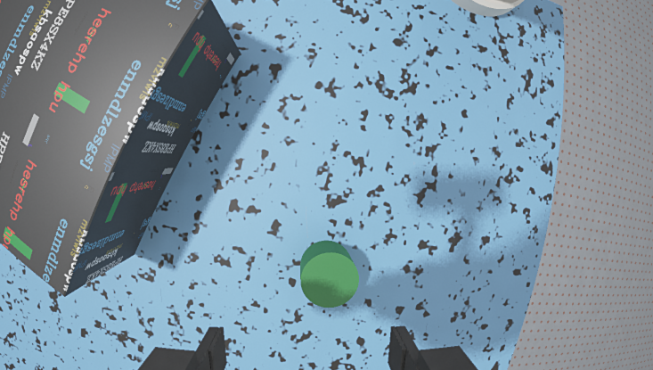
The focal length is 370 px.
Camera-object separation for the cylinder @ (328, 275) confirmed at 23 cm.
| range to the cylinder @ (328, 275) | 23 cm |
